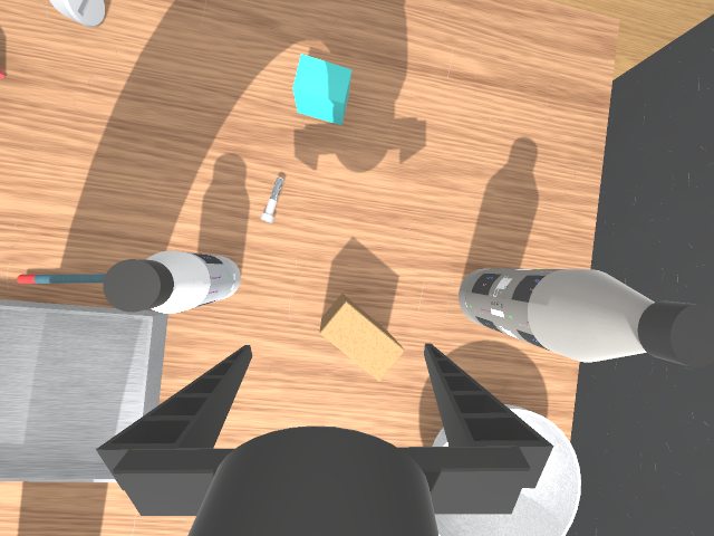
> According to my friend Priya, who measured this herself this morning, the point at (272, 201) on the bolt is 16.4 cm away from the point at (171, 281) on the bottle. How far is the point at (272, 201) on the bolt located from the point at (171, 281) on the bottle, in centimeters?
16.4
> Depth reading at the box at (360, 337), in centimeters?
27.2
